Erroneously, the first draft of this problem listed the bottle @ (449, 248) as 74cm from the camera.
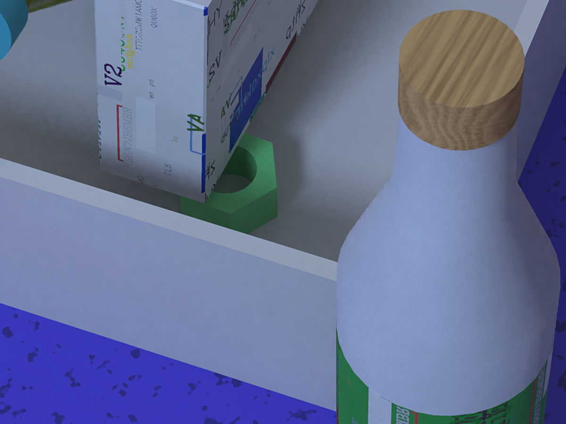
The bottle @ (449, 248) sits 66.1cm from the camera.
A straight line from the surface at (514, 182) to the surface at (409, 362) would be 5.9cm long.
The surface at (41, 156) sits 89.4cm from the camera.
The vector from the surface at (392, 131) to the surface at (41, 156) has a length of 12.1cm.
